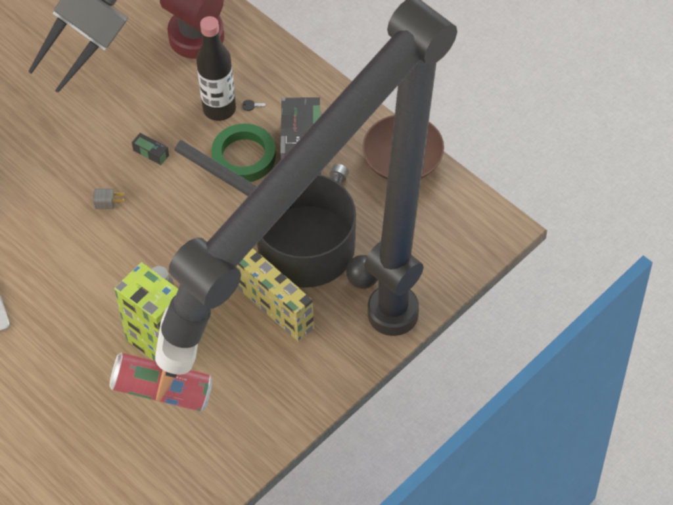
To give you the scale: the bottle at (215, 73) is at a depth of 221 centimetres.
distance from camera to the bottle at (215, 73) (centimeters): 221
